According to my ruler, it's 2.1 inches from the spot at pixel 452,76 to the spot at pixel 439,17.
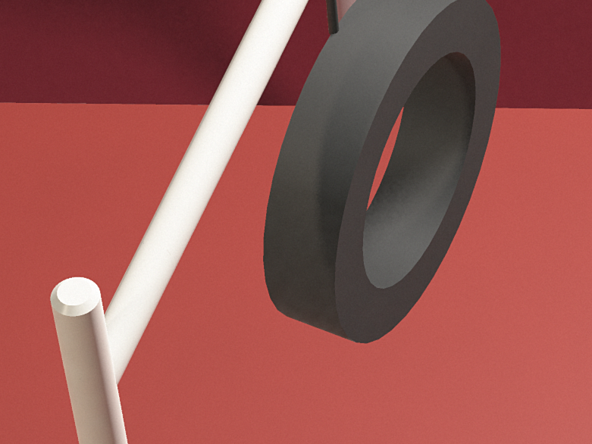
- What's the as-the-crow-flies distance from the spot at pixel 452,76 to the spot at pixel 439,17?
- 2.1 inches
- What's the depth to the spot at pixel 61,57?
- 91.6 inches
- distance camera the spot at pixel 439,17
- 37.6 inches
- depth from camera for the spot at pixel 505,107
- 89.3 inches
